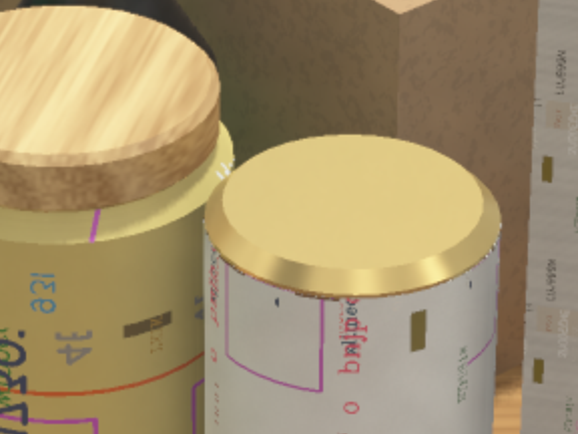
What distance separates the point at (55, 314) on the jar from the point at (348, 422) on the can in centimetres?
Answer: 7.2
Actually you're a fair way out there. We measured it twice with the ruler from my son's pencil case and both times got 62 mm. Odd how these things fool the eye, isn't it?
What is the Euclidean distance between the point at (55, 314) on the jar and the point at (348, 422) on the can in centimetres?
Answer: 6.2
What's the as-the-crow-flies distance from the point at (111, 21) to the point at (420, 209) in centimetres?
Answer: 8.4
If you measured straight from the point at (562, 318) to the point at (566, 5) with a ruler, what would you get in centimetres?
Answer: 6.7
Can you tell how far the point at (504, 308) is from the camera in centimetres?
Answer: 93.5
